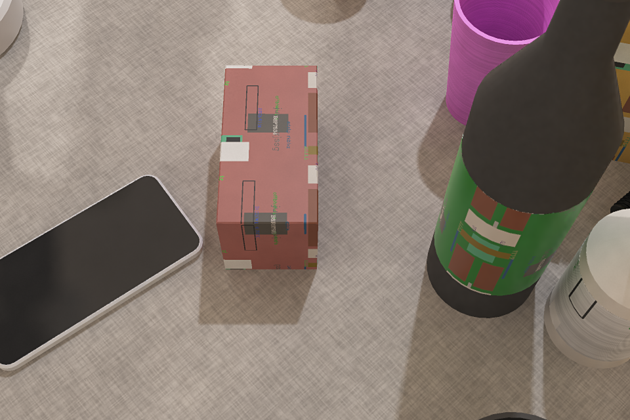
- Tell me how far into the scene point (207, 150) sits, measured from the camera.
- 63 centimeters
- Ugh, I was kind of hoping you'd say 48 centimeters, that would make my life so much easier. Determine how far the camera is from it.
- 63 centimeters
